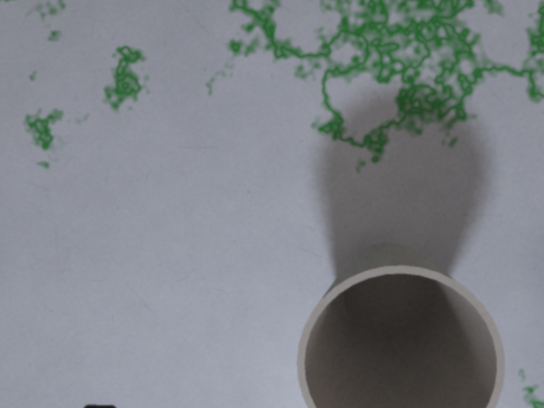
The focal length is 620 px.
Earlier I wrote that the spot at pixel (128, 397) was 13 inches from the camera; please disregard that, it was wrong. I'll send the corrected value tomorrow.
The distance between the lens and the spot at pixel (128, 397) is 14 inches.
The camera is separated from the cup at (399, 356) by 12 inches.
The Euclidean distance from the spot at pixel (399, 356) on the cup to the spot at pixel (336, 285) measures 4 inches.
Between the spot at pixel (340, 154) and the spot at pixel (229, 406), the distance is 6 inches.
